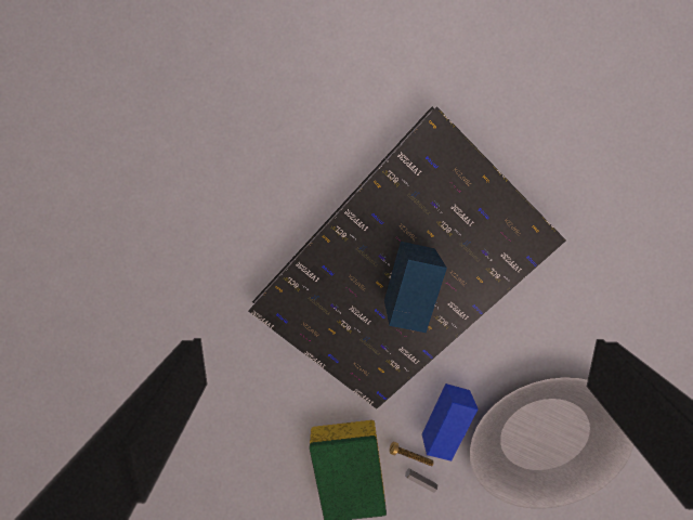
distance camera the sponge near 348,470 15.2 inches.
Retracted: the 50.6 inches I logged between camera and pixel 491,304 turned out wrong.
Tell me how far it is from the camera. 13.5 inches.
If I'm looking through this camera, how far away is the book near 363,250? 12.9 inches.
